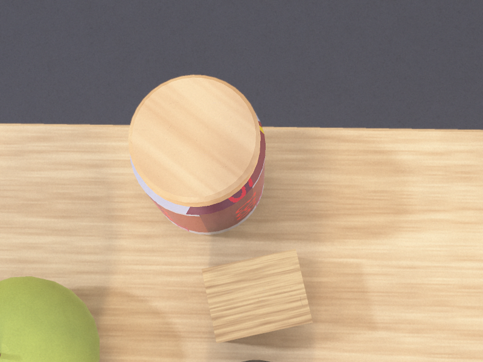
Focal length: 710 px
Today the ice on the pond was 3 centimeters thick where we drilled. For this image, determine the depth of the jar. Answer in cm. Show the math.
Actual size ≈ 6.3 cm
Opposite edges: (130, 154), (264, 154)
Size in the image = 264 - 130 = 134 px
Distance = focal length × actual size / size in the image = 710 × 6.3 / 134 = 33.4 cm
